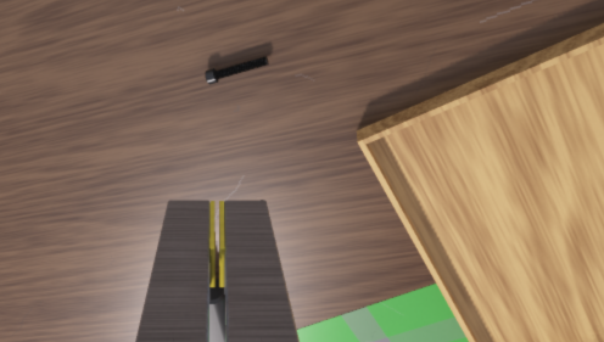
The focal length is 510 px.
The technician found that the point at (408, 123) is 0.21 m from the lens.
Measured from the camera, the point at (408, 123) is 0.21 m away.
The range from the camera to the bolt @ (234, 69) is 0.208 m.
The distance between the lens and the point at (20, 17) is 0.204 m.
